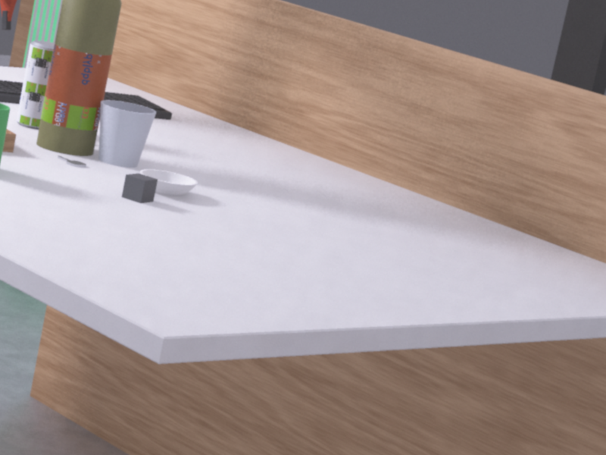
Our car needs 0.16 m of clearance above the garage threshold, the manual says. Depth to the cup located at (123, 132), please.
roughly 2.89 m

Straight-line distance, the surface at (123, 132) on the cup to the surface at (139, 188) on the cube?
roughly 0.23 m

